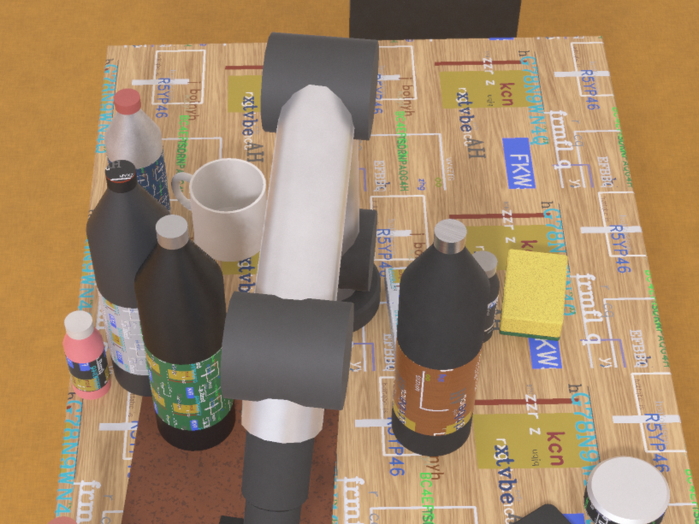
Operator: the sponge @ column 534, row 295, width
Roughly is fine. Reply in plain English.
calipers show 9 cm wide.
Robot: Measured across, the sponge @ column 534, row 295 comes to 9 cm.
